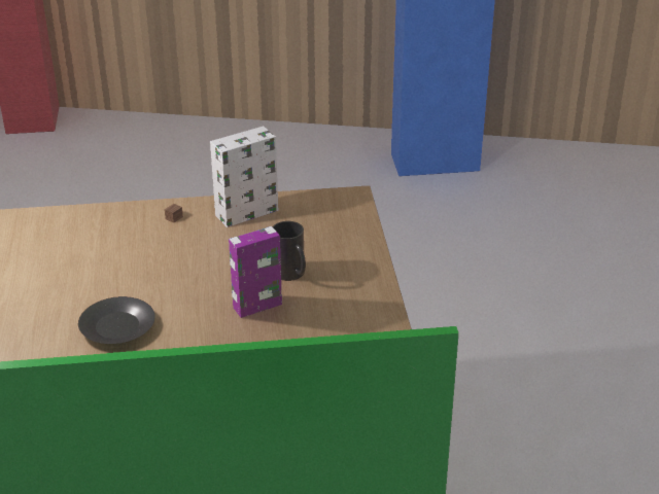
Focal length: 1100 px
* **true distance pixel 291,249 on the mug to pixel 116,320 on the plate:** 0.41 metres
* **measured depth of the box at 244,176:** 2.63 metres
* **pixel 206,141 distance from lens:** 4.9 metres
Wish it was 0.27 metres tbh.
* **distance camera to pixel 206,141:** 4.9 metres
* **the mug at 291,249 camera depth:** 2.45 metres
